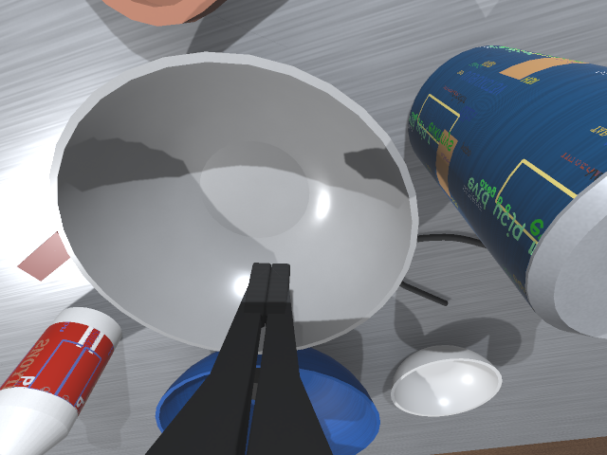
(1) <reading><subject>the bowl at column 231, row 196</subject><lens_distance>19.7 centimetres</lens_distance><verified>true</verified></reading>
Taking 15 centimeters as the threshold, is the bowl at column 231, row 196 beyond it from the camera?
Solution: Yes
